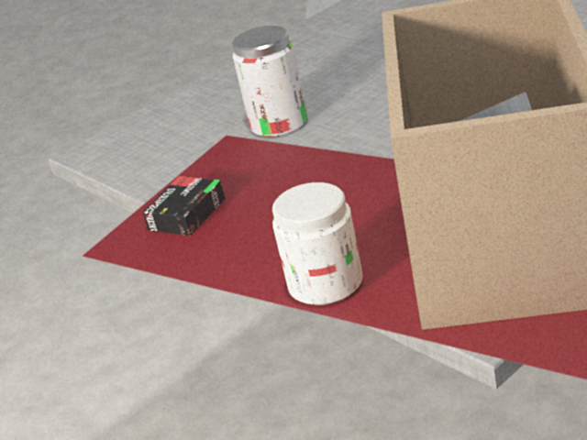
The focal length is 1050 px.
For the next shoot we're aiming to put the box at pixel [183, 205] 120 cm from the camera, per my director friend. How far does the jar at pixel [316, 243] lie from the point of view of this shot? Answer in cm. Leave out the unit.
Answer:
106.6
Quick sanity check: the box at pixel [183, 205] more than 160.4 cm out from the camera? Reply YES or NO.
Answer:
NO
